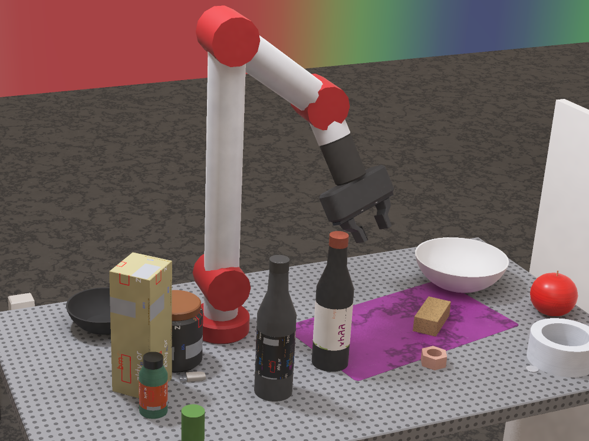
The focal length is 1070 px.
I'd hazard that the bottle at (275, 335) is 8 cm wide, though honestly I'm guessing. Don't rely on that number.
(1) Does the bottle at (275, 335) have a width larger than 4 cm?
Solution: Yes.
